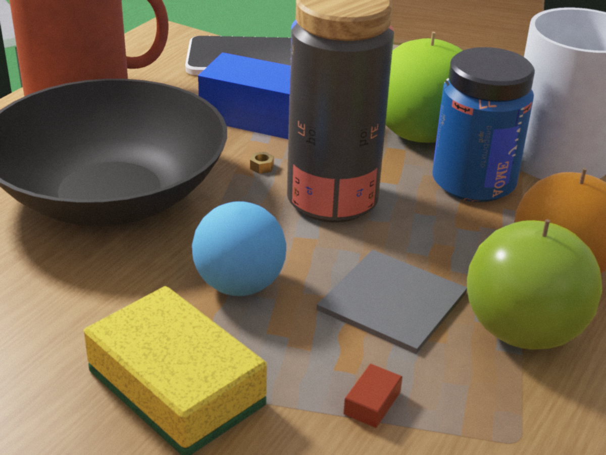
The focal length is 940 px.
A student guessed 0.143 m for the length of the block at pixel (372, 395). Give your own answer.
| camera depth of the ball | 0.54 m |
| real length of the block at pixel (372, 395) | 0.032 m |
